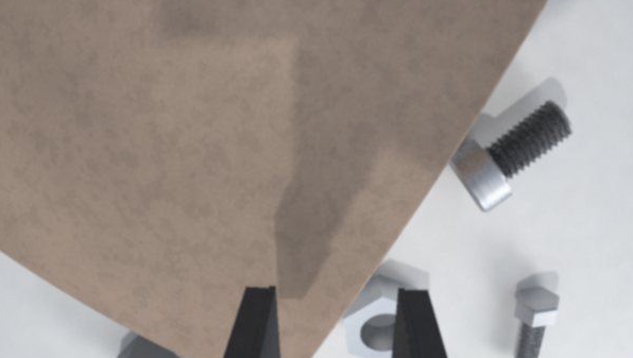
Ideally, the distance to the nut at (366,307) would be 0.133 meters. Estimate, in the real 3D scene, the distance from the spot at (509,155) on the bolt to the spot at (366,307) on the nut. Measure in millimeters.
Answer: In the real scene, the spot at (509,155) on the bolt and the spot at (366,307) on the nut are separated by 79mm, point to point.
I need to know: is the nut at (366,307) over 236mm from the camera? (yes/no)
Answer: no
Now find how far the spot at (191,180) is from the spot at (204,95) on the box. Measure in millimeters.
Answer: Going straight from the spot at (204,95) on the box to the spot at (191,180) covers 20mm.
